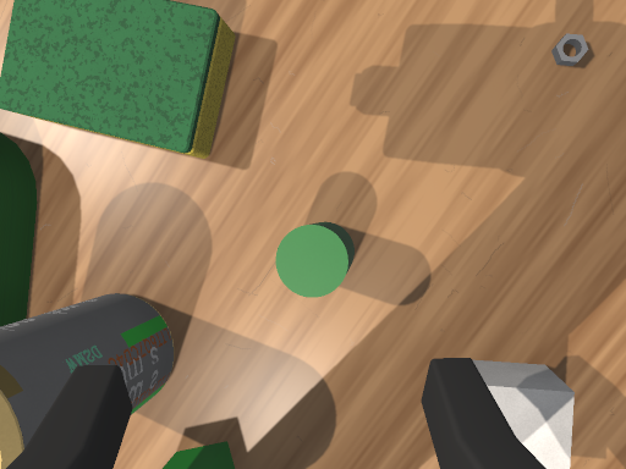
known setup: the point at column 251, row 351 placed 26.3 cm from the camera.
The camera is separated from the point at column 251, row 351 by 26.3 cm.
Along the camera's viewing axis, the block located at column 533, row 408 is 20.7 cm out.
